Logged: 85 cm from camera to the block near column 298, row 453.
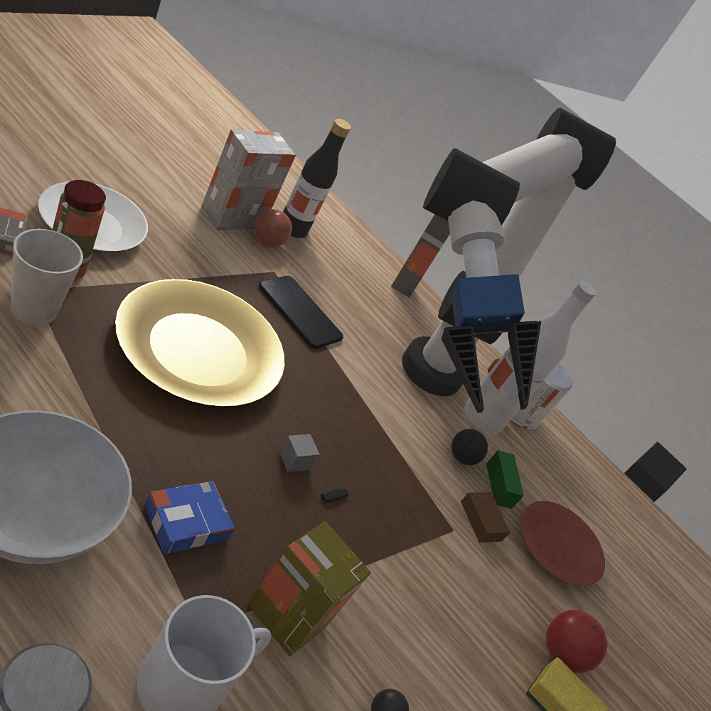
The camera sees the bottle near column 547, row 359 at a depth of 97 cm.
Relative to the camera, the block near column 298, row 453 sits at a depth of 85 cm.
